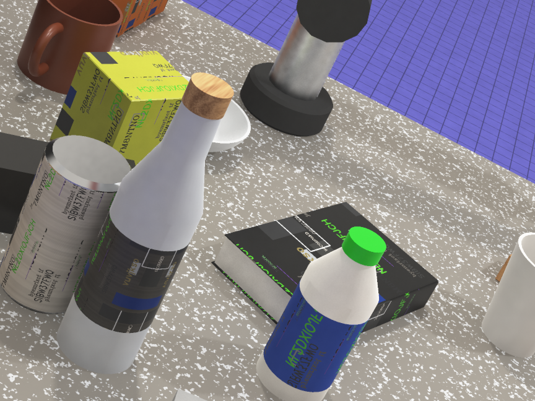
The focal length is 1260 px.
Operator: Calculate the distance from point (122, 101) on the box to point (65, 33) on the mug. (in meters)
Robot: 0.154
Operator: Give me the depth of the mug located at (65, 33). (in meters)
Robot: 1.185
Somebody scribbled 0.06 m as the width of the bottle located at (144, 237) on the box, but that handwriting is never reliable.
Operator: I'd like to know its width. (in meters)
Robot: 0.058
